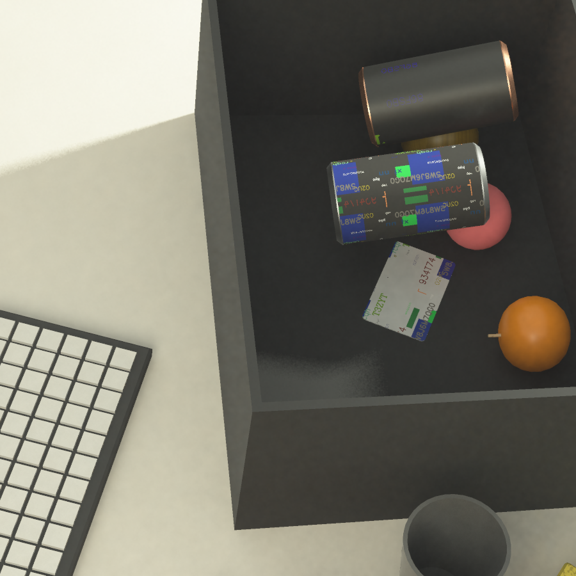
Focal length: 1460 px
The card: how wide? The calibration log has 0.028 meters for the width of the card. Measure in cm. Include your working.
True size ≈ 2.8 cm (as stated)
There's nothing to calculate: the width is 2.8 cm.
